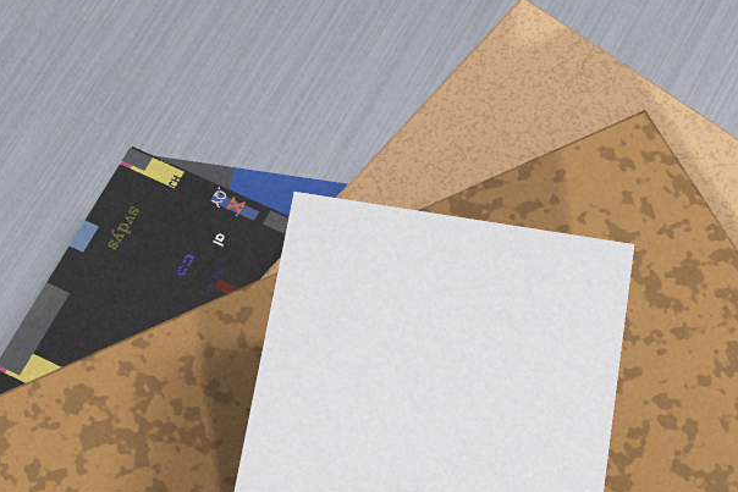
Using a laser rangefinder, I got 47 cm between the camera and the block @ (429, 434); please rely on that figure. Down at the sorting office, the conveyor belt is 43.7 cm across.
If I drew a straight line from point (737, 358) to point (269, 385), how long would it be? About 13.1 cm
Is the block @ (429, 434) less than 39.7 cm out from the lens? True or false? False
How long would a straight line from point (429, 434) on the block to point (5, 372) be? About 21.6 cm
